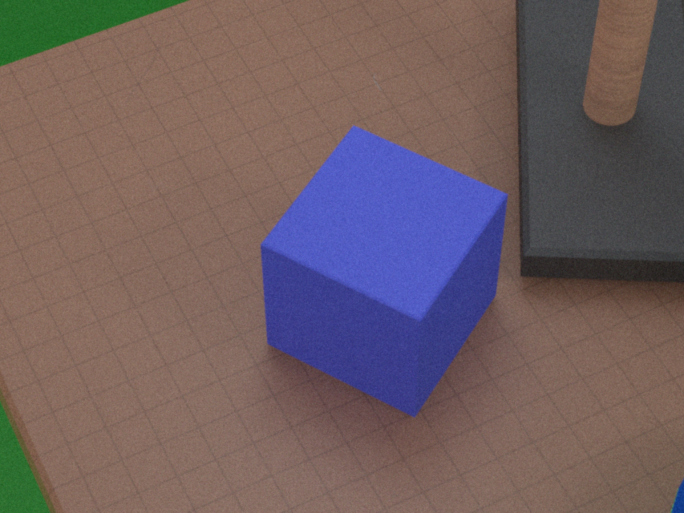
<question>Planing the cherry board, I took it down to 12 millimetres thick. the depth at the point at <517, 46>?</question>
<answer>The point at <517, 46> sits about 596 millimetres away.</answer>
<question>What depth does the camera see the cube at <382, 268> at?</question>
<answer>The camera is 484 millimetres from the cube at <382, 268>.</answer>
